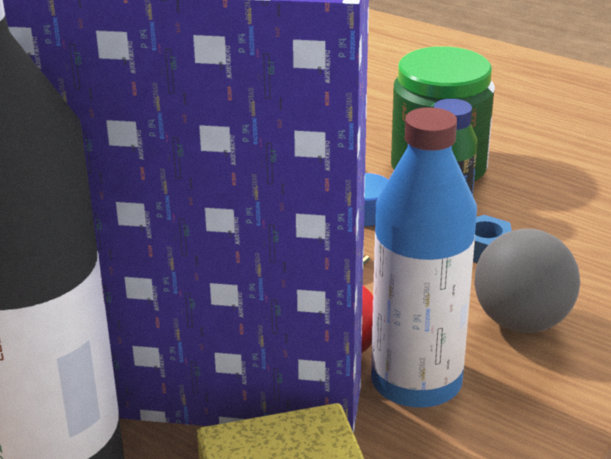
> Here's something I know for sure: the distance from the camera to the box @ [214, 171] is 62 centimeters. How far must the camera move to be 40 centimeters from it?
22 centimeters
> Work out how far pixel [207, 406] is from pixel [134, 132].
19.4 centimeters
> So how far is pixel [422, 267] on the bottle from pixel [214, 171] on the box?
14.4 centimeters
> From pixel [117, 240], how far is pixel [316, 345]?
13.3 centimeters
